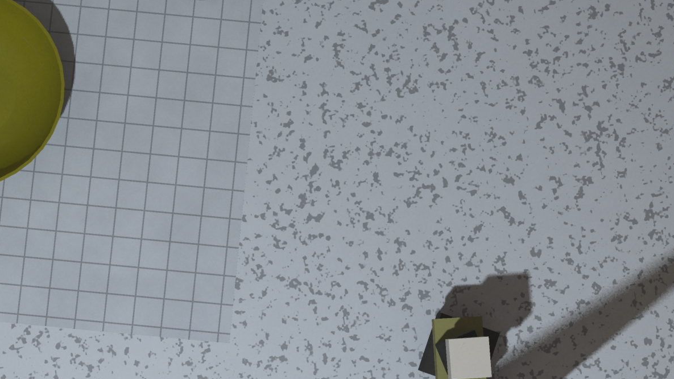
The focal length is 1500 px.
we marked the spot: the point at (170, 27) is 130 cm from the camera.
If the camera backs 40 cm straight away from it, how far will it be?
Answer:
That would be 170 cm.
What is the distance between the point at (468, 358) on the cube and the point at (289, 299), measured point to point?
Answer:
20 cm
